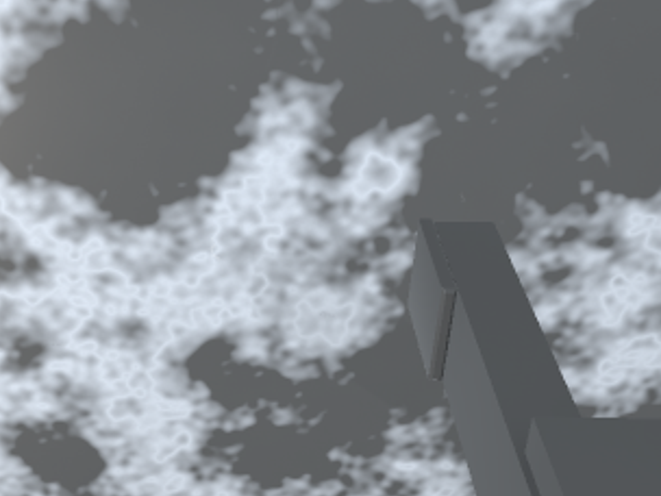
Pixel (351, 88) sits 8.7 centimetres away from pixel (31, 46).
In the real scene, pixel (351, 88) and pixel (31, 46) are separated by 8.7 centimetres, point to point.
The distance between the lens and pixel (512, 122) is 30.2 centimetres.
